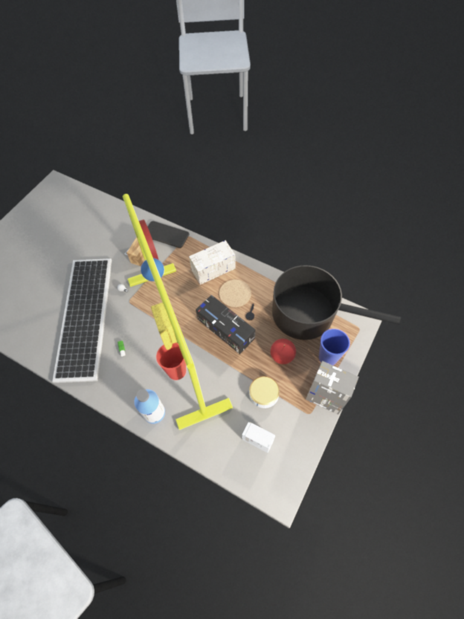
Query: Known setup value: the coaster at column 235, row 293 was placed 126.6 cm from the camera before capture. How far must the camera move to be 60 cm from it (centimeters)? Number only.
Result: 66.6
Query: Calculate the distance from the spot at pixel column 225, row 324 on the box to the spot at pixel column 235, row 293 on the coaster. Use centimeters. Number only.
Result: 14.7
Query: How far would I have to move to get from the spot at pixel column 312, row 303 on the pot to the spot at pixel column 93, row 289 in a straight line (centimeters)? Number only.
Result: 64.9
